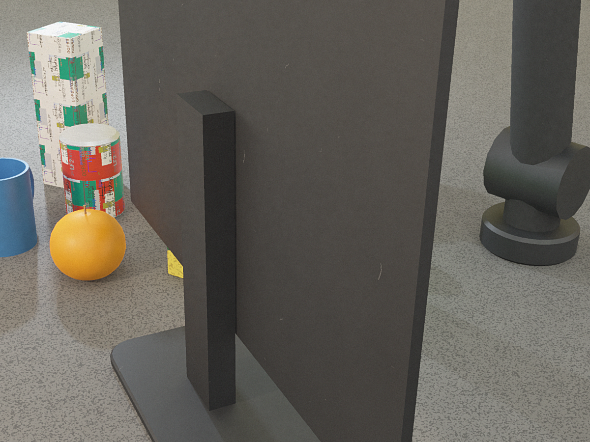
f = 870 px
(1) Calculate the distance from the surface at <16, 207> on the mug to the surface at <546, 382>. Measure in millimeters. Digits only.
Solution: 608
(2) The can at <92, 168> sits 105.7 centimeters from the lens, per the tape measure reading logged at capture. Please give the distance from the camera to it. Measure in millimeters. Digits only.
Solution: 1057
